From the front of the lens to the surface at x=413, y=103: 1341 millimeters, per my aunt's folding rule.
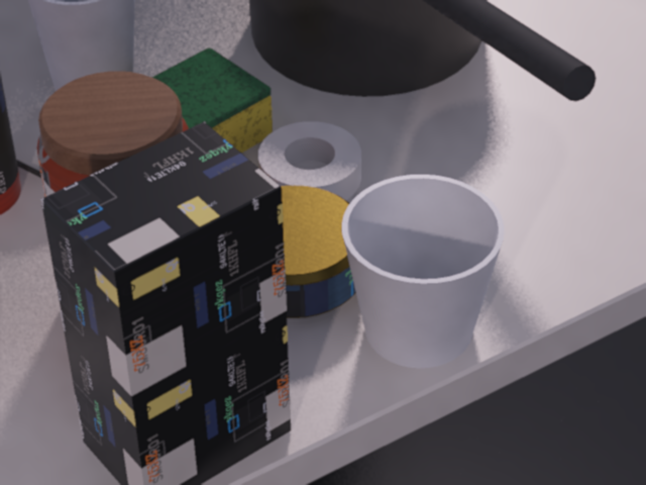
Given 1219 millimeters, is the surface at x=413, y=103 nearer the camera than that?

No

